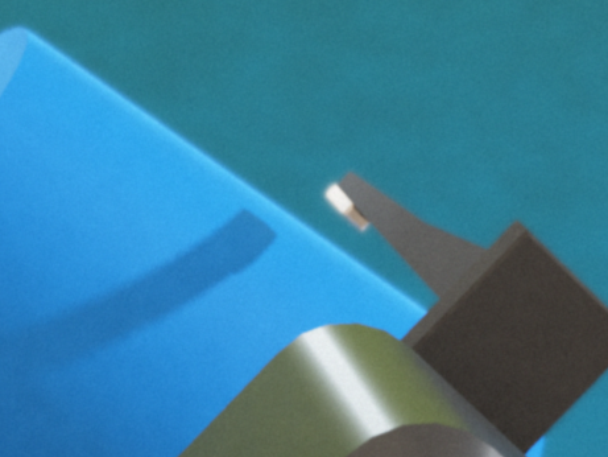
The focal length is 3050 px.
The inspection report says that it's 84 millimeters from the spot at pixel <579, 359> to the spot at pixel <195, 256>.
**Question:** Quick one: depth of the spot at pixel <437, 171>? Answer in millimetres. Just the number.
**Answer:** 2209

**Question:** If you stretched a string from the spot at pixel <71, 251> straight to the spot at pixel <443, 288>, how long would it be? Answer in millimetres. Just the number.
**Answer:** 63

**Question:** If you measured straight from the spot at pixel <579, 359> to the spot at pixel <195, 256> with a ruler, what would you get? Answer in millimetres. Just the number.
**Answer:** 84

